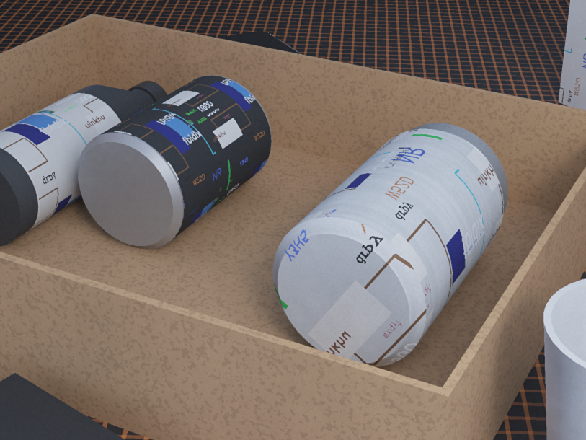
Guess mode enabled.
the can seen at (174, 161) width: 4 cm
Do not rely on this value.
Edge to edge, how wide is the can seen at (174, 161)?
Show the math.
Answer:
Depth: about 63.4 cm
Edges: (138, 112), (212, 207)
Apparent size = sqrt((212 - 138)^2 + (207 - 112)^2) = 120 px
Focal length: about 1070 px
True size = depth * apparent size / focal length = 63.4 * 120 / 1070 = 7.1 cm
